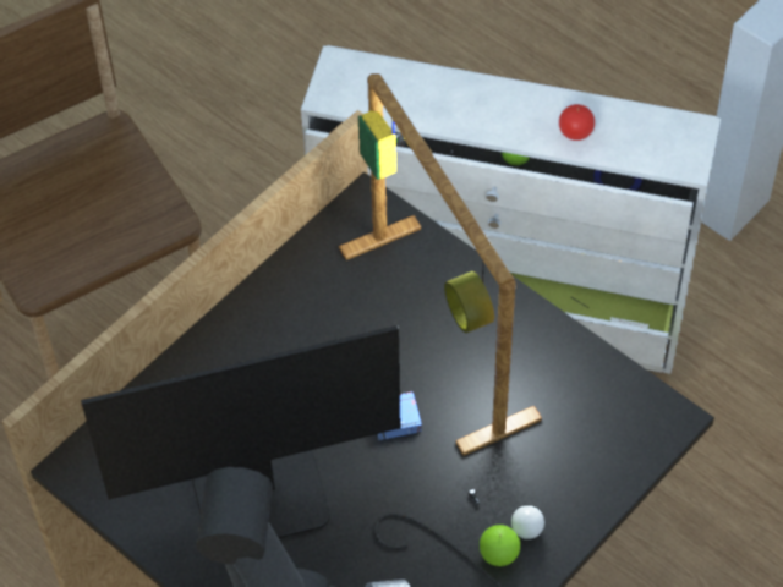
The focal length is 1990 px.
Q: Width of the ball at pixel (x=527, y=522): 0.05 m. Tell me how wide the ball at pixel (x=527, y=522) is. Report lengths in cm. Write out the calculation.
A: True span ≈ 5.0 cm (given)
There's nothing to calculate: the width is 5.0 cm.
